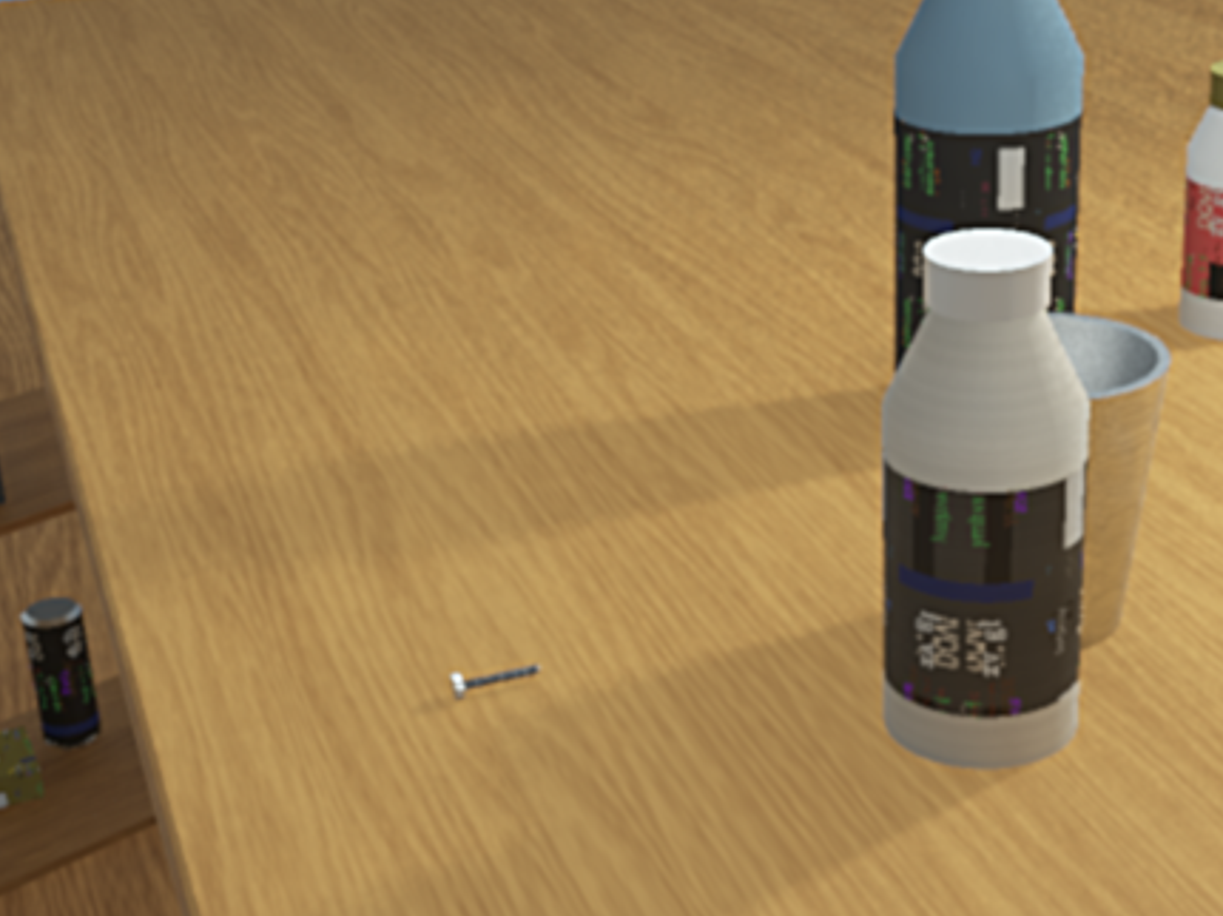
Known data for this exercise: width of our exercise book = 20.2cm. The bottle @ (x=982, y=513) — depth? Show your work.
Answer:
Actual span ≈ 4.9 cm
Endpoints: (883, 499), (1085, 499)
Span in the image = 1085 - 883 = 202 px
Focal length ≈ 2240 px
Depth = focal length · actual span / span in the image = 2240 · 4.9 / 202 = 54.3 cm
